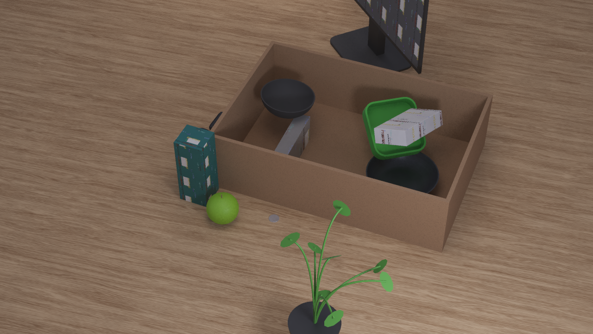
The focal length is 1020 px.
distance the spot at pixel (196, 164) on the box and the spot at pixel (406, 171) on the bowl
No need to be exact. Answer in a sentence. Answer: Measured in 3D, the distance from the spot at pixel (196, 164) on the box to the spot at pixel (406, 171) on the bowl is 0.5 metres.
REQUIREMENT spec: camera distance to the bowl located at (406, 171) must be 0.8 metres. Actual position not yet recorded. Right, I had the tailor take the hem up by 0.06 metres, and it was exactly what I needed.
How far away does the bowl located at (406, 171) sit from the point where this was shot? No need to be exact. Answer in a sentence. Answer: The range from the camera to the bowl located at (406, 171) is 2.6 metres.
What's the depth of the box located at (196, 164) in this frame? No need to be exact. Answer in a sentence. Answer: Along the camera's viewing axis, the box located at (196, 164) is 2.4 metres out.
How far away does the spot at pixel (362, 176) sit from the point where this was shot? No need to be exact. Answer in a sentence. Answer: The distance from the camera to the spot at pixel (362, 176) is 2.3 metres.
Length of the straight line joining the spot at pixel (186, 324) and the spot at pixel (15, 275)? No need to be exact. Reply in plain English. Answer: Straight-line distance, the spot at pixel (186, 324) to the spot at pixel (15, 275): 0.4 metres.
